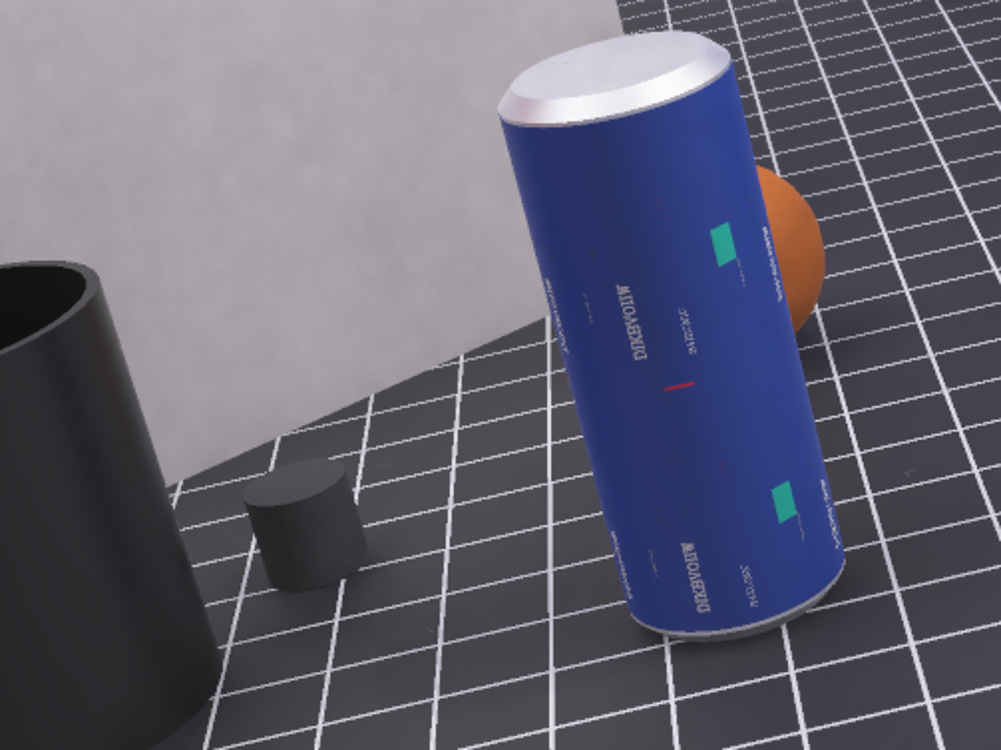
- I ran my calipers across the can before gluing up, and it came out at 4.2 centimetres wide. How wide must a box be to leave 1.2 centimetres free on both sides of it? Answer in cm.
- 6.6 centimetres
